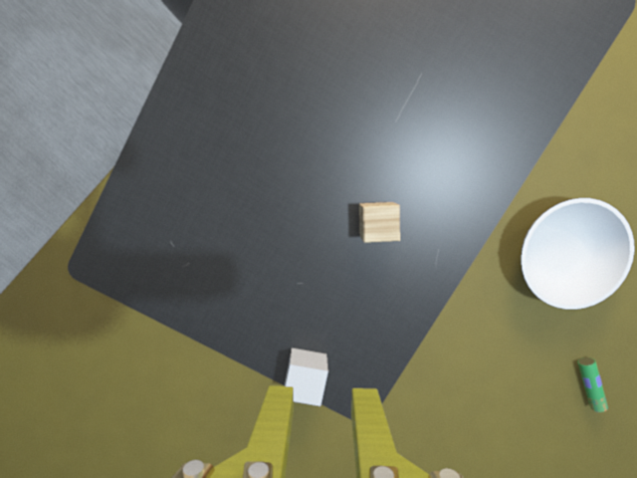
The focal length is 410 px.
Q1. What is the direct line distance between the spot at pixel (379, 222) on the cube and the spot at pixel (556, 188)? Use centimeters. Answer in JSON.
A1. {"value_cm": 17}

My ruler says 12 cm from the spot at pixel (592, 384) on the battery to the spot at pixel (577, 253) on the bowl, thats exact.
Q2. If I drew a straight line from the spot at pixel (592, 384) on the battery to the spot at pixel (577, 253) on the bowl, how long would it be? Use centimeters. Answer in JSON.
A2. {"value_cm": 12}

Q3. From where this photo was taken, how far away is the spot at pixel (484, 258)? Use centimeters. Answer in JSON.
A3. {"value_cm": 36}

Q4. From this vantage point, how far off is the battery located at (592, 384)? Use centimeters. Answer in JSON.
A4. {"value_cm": 37}

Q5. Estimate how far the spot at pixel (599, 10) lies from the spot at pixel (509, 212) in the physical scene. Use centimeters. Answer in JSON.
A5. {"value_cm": 17}

